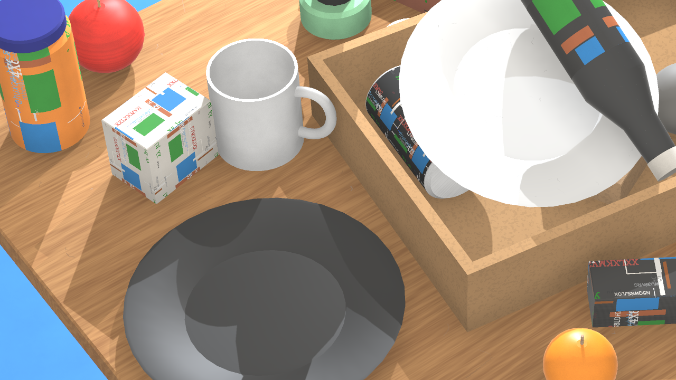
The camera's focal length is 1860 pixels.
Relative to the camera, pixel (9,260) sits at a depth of 8.8 ft.
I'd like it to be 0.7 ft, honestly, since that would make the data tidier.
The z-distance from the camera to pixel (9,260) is 8.8 ft.
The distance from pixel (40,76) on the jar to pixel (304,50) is 0.9 ft.
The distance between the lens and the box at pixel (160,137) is 5.4 ft.
